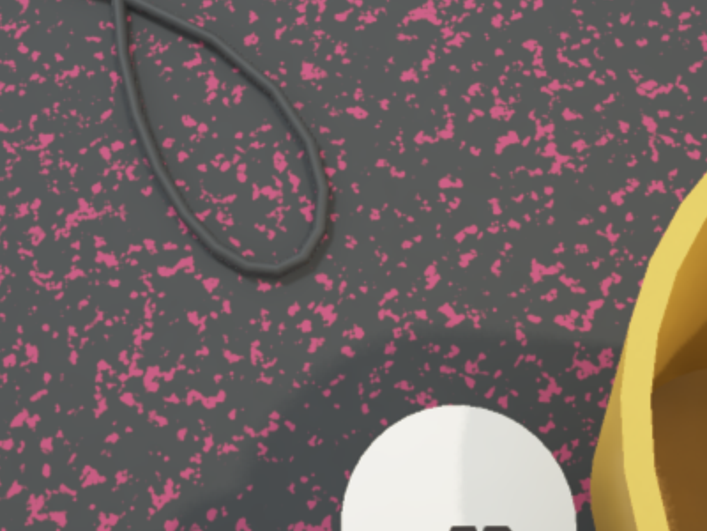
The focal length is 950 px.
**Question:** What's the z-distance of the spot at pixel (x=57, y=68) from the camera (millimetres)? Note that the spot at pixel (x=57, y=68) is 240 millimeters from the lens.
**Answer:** 240

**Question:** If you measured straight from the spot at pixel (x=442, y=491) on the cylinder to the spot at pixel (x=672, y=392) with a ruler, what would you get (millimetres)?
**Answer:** 96

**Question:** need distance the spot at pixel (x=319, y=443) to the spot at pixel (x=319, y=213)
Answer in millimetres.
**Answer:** 52

